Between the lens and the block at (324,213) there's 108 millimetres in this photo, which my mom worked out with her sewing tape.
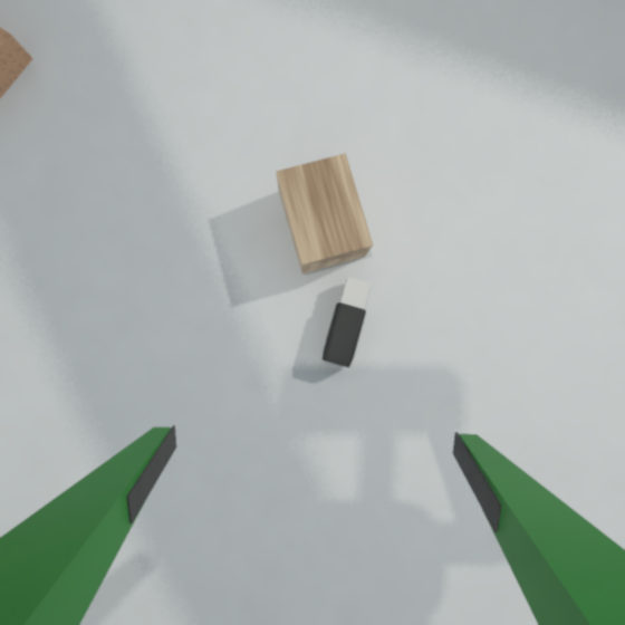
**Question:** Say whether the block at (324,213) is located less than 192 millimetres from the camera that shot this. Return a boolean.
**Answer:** true

